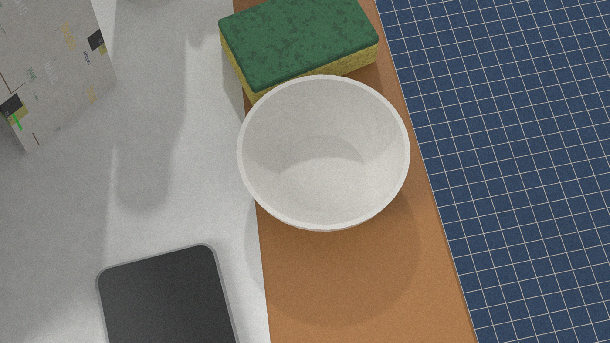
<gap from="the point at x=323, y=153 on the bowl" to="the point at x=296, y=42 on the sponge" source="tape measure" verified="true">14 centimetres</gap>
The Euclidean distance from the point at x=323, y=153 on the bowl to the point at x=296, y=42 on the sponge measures 14 centimetres.
